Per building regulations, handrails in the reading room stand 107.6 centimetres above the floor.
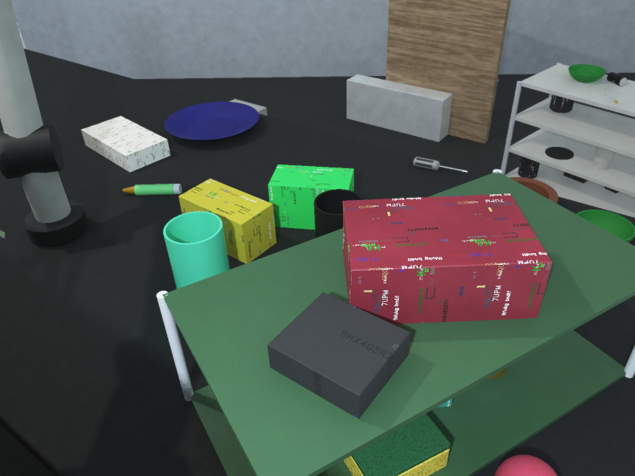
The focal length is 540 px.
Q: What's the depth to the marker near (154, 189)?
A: Approximately 94.2 centimetres
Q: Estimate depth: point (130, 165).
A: Approximately 101.9 centimetres
